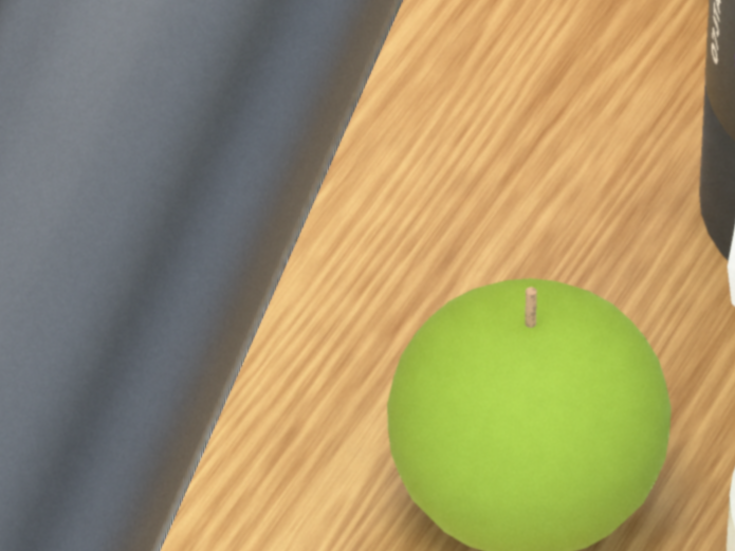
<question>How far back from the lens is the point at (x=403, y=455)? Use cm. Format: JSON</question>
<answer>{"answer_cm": 102}</answer>
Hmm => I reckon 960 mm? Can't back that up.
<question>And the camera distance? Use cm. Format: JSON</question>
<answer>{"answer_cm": 102}</answer>
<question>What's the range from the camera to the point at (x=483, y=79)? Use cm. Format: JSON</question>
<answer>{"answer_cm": 116.5}</answer>
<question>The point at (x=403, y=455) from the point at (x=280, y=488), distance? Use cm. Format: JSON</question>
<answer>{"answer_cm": 4.9}</answer>
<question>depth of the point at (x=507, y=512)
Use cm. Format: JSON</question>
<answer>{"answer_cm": 100.8}</answer>
